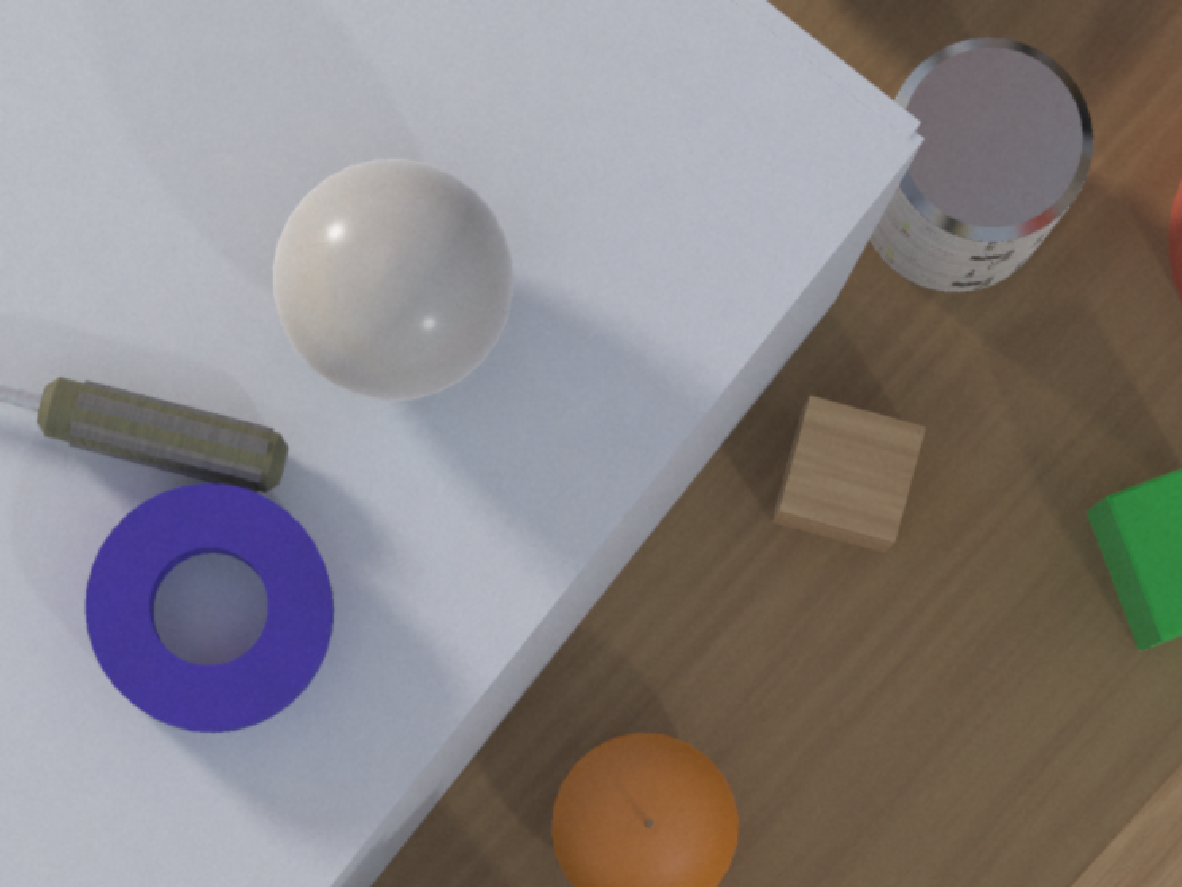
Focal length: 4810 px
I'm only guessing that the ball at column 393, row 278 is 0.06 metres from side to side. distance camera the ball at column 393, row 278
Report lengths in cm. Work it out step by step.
Actual size ≈ 6.3 cm
Edges: (274, 279), (512, 279)
Size in pixels = 512 − 274 = 238 px
Distance = focal length × actual size / size in pixels = 4810 × 6.3 / 238 = 127.3 cm
